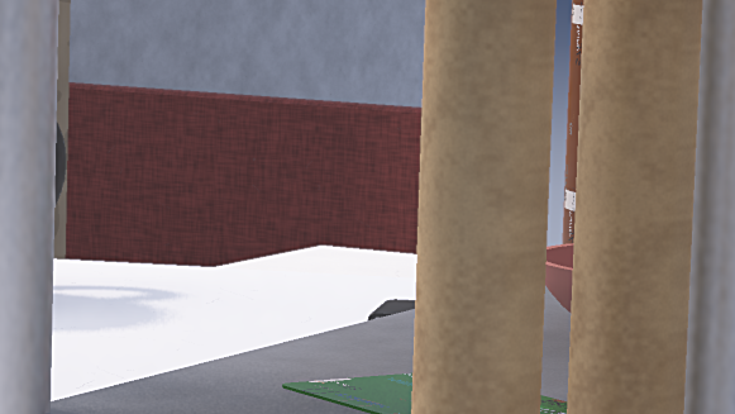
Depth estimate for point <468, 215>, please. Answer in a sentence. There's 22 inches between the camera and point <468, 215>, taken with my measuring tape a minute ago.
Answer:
It's 22 inches.
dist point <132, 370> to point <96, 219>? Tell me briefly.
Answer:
132 inches
